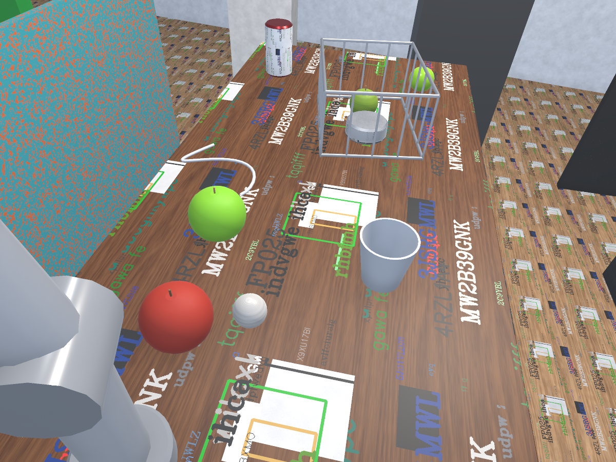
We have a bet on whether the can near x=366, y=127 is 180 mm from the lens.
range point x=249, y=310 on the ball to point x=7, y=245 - 317 mm.
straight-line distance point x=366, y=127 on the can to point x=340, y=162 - 98 mm.
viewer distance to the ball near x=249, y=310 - 514 mm.
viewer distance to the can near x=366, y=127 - 854 mm.
